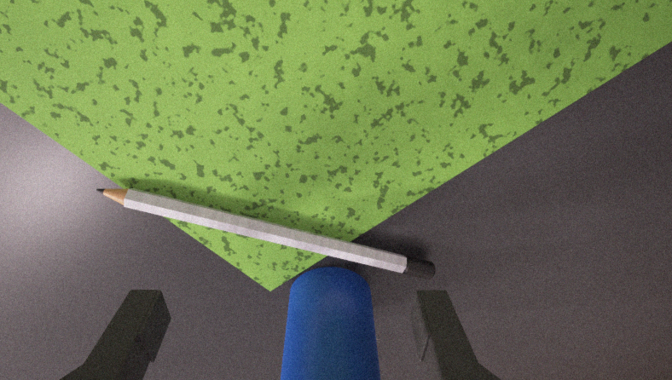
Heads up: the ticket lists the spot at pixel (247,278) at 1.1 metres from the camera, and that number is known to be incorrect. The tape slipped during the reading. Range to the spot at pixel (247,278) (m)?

Approx. 0.159 metres

